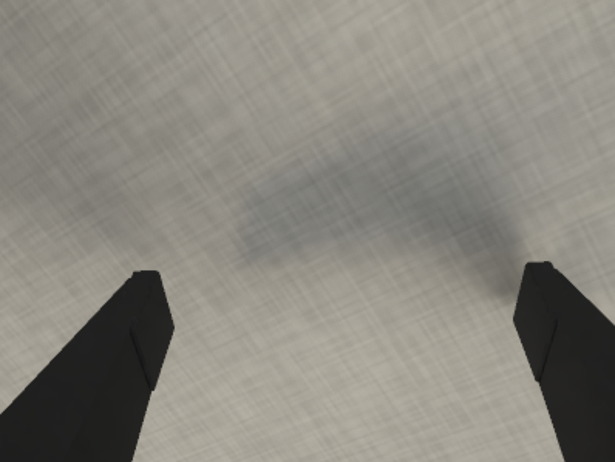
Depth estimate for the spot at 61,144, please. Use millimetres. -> Maybe 144 mm.
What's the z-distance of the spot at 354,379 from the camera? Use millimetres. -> About 160 mm.
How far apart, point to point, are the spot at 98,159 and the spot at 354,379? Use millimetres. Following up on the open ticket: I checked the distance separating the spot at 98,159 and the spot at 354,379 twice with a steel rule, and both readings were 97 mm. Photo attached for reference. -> Using the given value, 97 mm.
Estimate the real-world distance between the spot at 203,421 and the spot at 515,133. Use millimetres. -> It comes to 132 mm.
